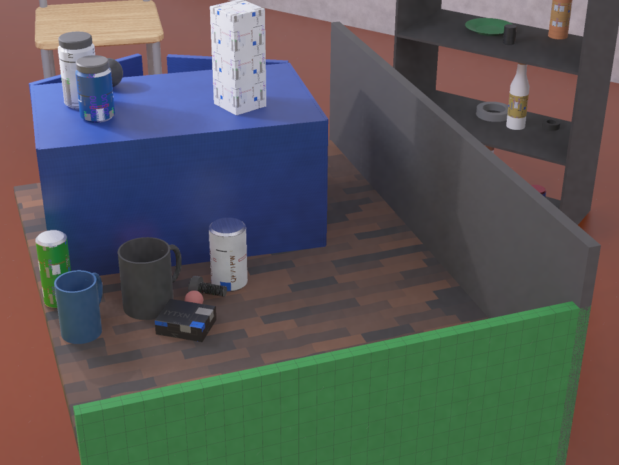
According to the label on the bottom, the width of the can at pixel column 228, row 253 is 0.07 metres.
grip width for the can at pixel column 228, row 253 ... 0.07 metres
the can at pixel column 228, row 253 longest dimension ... 0.15 metres
